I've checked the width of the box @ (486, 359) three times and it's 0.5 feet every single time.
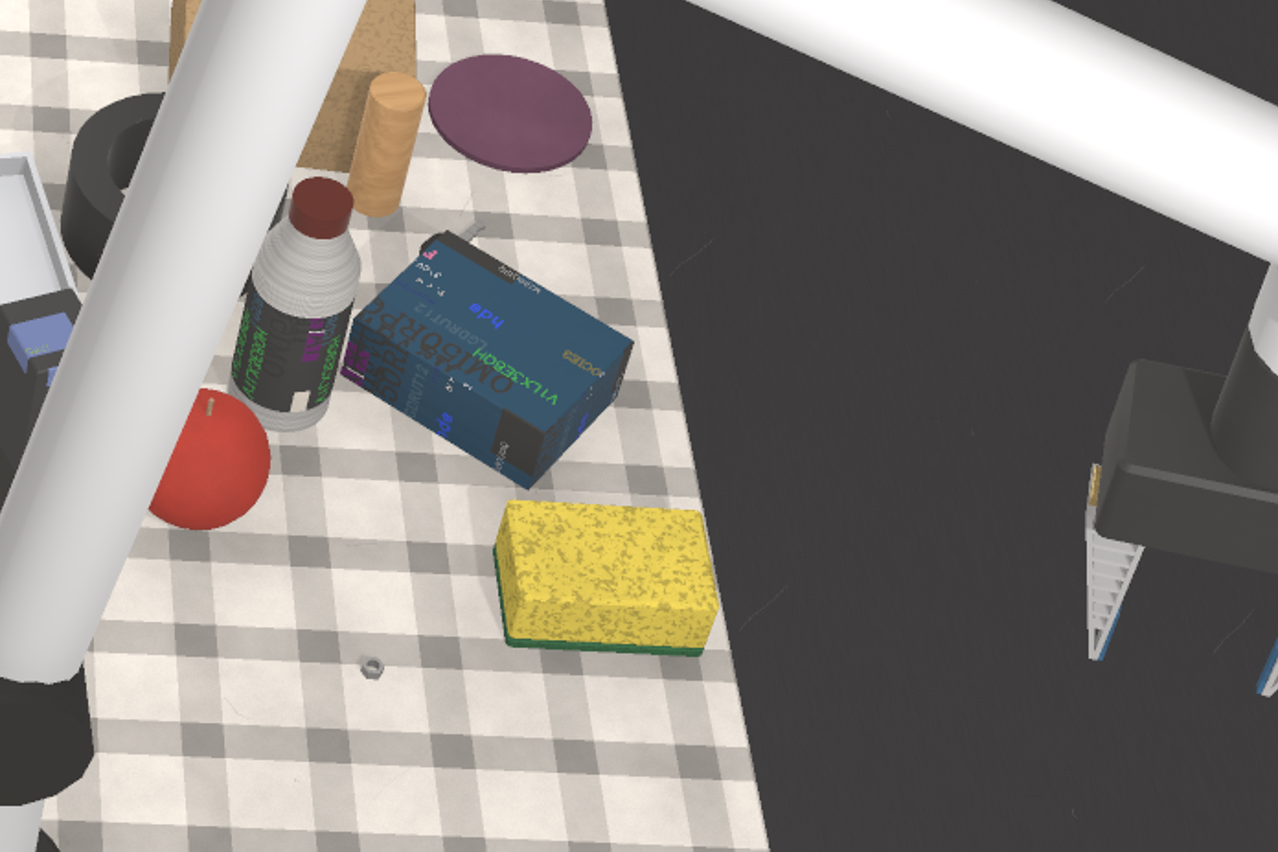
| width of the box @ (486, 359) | 0.5 feet |
